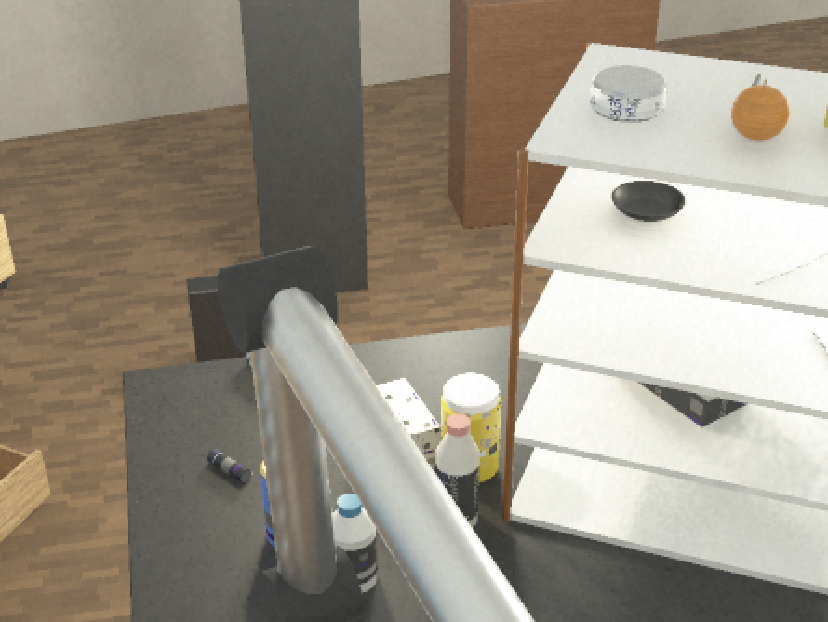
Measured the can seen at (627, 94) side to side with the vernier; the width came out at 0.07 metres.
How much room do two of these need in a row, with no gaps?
0.14 metres.
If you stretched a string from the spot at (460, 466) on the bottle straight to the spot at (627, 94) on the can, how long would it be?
Roughly 0.44 metres.
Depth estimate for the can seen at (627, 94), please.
Roughly 1.26 metres.
